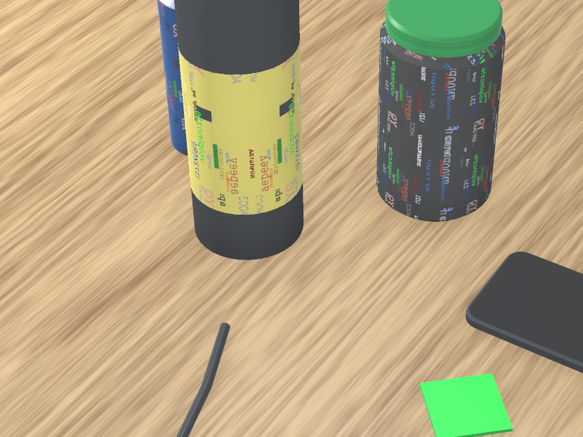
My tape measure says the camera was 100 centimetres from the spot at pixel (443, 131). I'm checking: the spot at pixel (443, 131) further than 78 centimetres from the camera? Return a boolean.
true

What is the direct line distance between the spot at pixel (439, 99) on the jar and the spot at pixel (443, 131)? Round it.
3 centimetres

